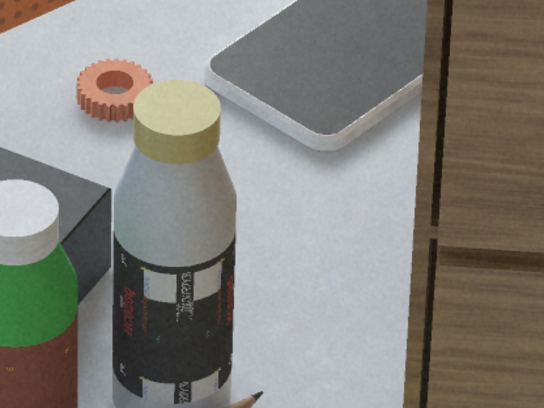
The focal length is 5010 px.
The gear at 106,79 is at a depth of 1.93m.
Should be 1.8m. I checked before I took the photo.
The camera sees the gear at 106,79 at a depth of 1.8m.
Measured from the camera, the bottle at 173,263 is 1.62m away.
